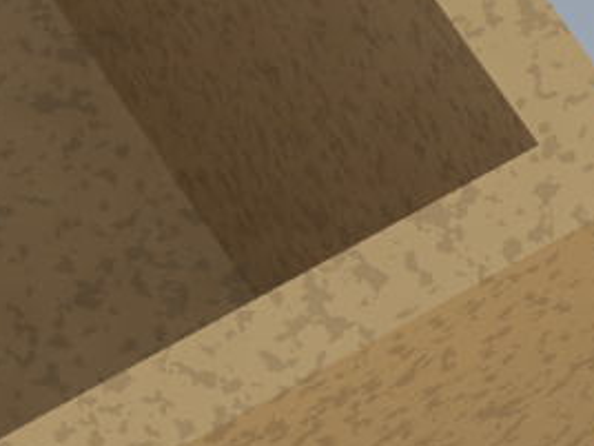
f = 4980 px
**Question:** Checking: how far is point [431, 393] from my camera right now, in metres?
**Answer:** 0.487 m

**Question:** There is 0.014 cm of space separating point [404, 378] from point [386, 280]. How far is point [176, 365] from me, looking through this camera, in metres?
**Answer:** 0.465 m

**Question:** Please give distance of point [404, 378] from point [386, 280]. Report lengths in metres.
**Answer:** 0.014 cm can't be right. It looks like about 0.014 m.

